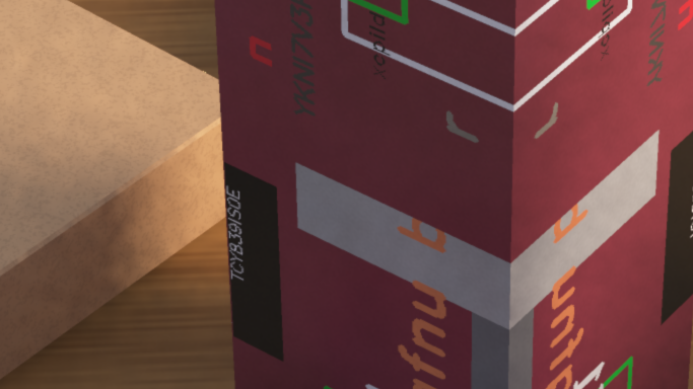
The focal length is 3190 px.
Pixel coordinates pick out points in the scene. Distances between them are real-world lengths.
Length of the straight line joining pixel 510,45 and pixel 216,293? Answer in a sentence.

I get 18.8 centimetres.

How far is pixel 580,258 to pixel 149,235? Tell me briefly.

Roughly 14.6 centimetres in a straight line.

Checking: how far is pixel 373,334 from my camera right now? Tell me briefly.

Roughly 63.7 centimetres from the viewpoint.

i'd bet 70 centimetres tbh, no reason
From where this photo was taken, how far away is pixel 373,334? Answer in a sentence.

That's 63.7 centimetres.

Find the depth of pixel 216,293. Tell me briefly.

73.8 centimetres or so.

